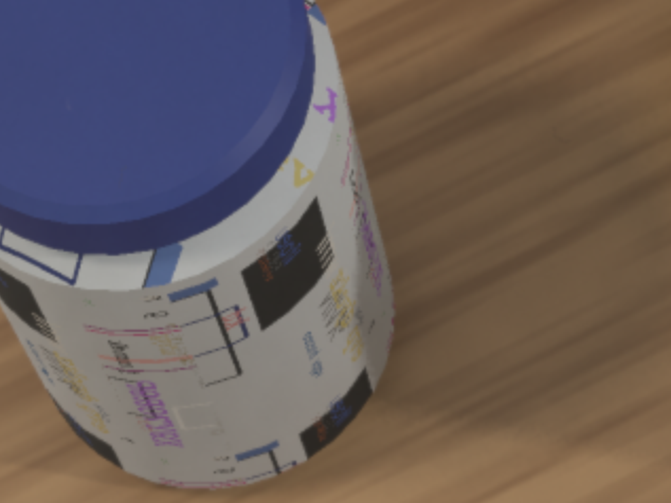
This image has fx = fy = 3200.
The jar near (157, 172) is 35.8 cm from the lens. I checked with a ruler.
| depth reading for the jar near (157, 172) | 35.8 cm. |
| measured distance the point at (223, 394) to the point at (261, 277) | 2.9 cm. |
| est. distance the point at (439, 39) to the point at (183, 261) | 10.5 cm. |
